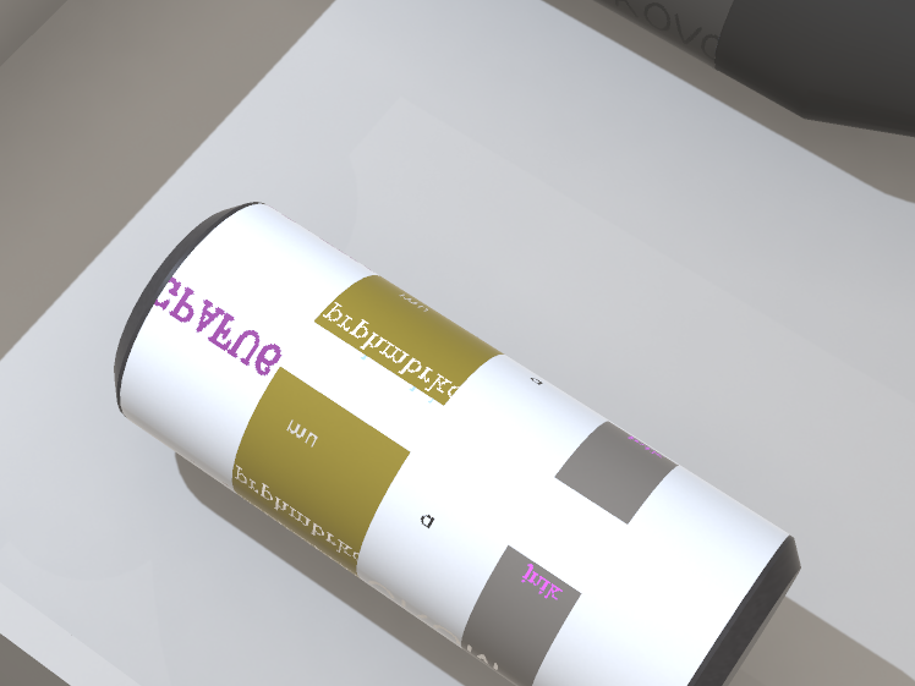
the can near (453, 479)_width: 51mm.
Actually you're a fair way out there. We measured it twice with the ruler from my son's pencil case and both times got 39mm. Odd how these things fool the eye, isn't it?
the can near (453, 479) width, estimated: 39mm.
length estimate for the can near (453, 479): 101mm.
